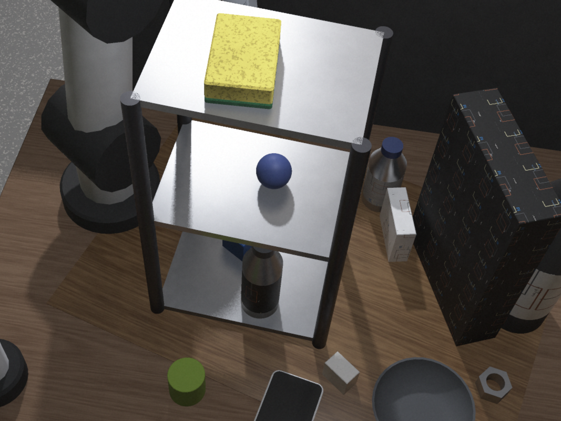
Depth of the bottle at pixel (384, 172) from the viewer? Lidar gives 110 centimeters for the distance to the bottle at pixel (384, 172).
110 centimeters from the camera.
